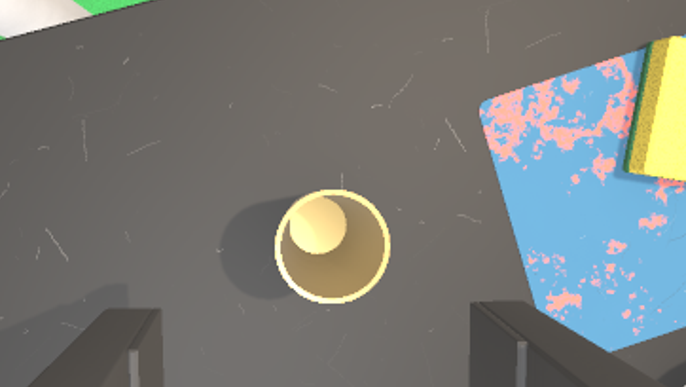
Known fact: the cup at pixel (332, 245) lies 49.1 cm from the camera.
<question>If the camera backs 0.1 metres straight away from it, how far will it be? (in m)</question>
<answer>0.591 metres</answer>
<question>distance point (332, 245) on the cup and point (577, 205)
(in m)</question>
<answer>approx. 0.22 metres</answer>
